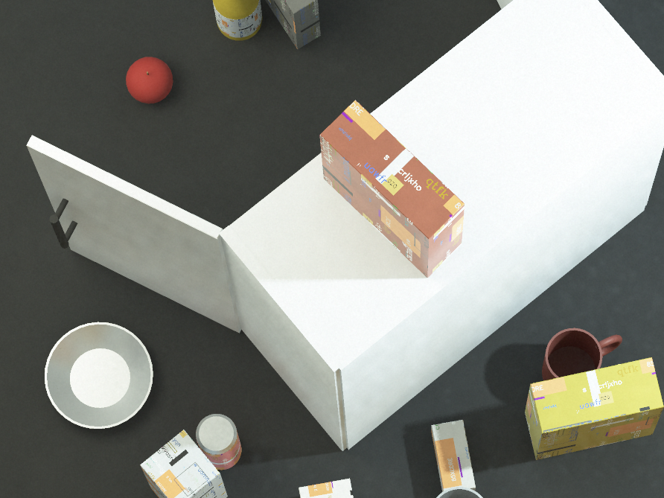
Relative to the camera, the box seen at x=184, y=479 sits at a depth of 436 centimetres.
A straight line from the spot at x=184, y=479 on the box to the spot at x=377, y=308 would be 47 centimetres long.
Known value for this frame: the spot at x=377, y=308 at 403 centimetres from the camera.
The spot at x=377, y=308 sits 403 centimetres from the camera.
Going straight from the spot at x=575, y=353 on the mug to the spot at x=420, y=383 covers 22 centimetres.
